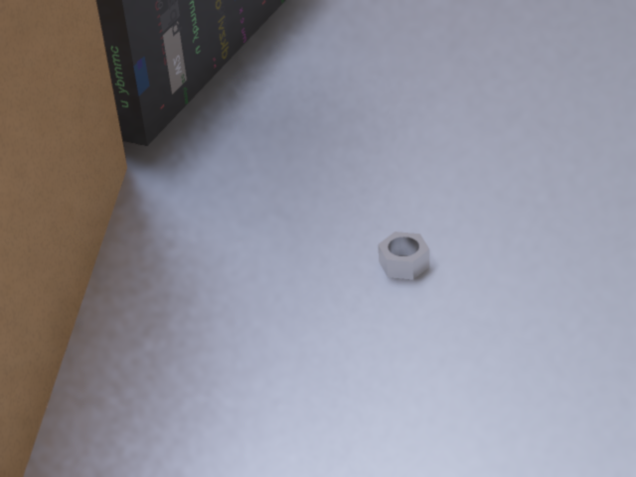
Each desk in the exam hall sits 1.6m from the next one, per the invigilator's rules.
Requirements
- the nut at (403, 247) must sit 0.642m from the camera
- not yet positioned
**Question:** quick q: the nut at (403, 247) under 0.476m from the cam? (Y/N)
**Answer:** Y.

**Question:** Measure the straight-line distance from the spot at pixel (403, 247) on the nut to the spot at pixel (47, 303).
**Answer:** Approximately 0.103m.

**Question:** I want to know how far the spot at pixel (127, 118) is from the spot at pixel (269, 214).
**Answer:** Approximately 0.063m.

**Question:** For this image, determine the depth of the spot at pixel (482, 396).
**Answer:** Approximately 0.343m.

